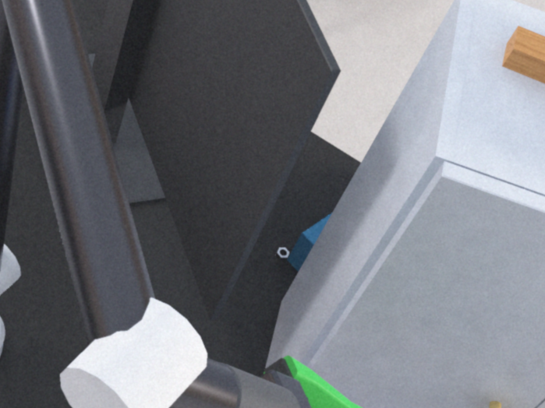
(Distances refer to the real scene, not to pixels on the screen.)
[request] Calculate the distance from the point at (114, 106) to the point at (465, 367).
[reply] Approx. 52.3 centimeters.
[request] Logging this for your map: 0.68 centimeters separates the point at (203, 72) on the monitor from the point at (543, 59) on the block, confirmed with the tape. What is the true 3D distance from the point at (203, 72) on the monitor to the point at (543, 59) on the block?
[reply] 0.68 centimeters can't be right. It looks like about 34.7 centimeters.
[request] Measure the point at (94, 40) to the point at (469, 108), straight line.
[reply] Approx. 72 centimeters.
